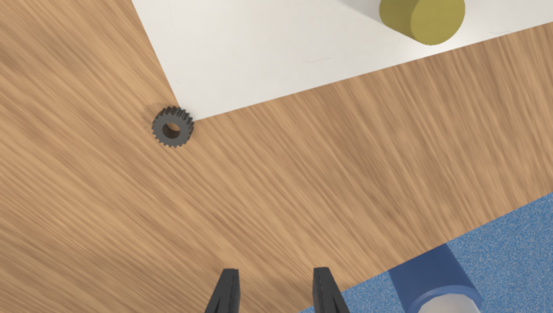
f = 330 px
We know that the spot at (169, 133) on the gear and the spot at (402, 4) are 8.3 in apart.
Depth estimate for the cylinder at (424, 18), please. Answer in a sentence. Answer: In camera coordinates, the cylinder at (424, 18) has a depth of 8 in.
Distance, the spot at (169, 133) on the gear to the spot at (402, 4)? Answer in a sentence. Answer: The direct distance between the spot at (169, 133) on the gear and the spot at (402, 4) works out to 8.3 in.
